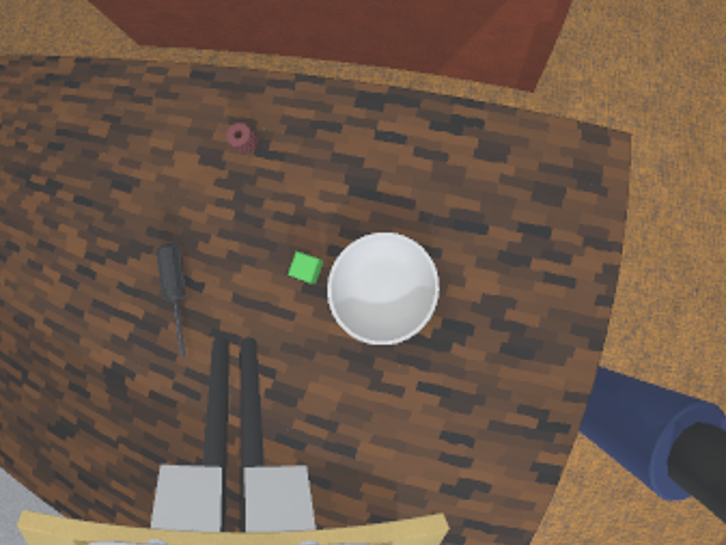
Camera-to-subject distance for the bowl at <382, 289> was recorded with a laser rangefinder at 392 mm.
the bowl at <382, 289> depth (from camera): 392 mm
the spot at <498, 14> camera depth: 730 mm
